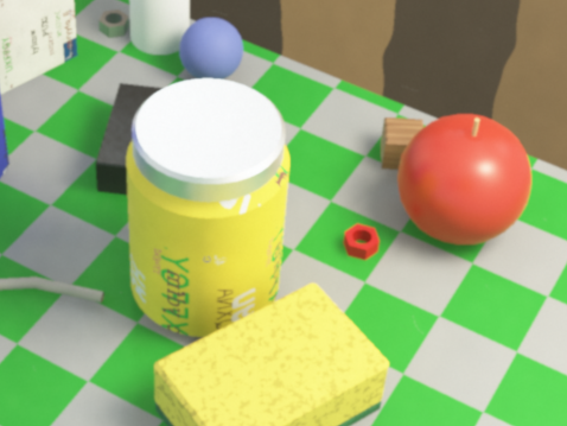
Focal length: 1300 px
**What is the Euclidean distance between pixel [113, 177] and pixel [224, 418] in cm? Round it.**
18 cm

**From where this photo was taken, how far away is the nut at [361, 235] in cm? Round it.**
68 cm

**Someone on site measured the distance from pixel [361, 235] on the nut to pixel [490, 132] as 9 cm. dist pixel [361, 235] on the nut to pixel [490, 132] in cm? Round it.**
9 cm

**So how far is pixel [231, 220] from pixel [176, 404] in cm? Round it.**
9 cm

